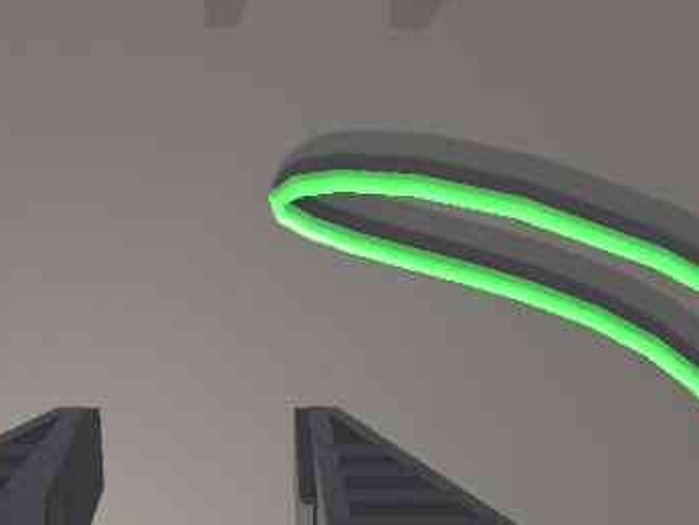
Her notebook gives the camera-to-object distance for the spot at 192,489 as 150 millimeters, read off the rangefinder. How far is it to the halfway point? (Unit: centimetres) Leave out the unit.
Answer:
7.5
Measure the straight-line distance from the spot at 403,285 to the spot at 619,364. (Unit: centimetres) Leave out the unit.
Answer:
3.7
